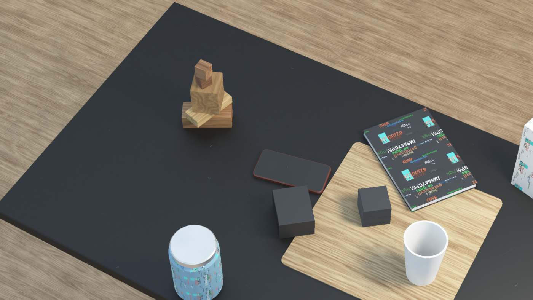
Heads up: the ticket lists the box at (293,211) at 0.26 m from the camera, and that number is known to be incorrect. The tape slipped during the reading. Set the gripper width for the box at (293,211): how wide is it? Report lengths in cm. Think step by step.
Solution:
Depth ≈ 214.8 cm
Endpoints: (275, 214), (312, 209)
Size in pixels = √((312 - 275)² + (214 - 209)²) = 37 px
Focal length ≈ 1170 px
Physical size = depth × size in pixels / focal length = 214.8 × 37 / 1170 = 6.8 cm
